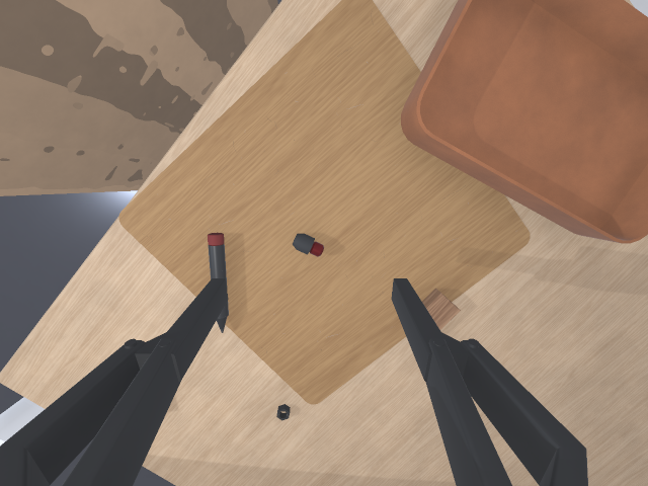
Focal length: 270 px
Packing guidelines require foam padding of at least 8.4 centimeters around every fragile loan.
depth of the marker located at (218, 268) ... 30.3 centimeters
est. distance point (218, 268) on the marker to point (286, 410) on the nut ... 20.8 centimeters
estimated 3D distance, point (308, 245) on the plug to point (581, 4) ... 34.3 centimeters
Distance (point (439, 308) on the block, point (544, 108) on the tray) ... 24.5 centimeters
